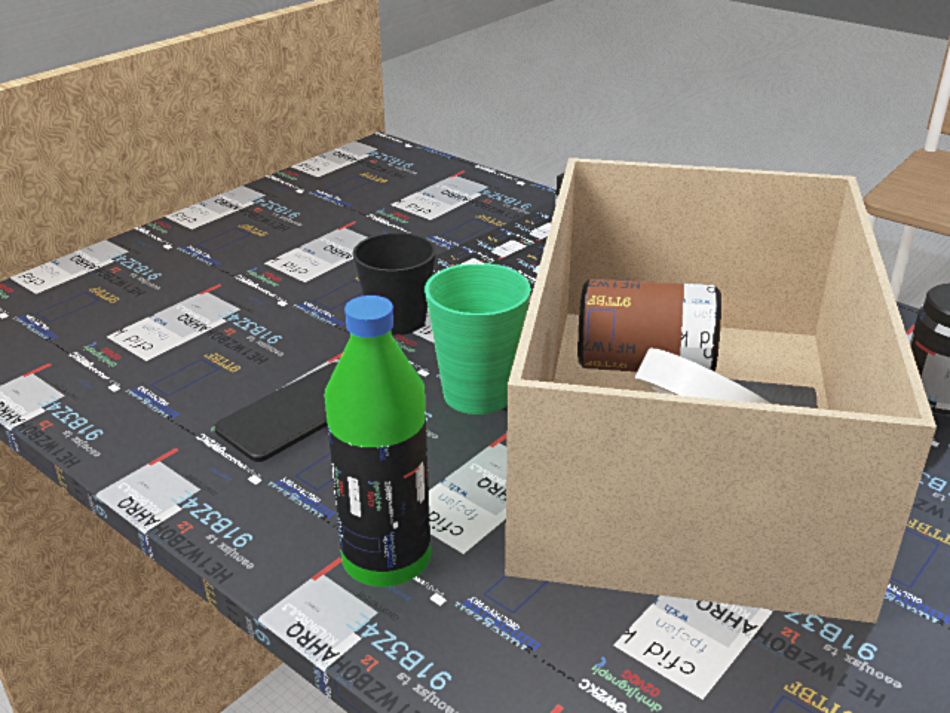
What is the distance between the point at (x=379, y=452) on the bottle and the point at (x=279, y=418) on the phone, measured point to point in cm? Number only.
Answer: 24.9
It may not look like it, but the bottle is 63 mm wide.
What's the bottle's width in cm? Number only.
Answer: 6.3
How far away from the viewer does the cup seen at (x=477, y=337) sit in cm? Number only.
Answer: 84.7
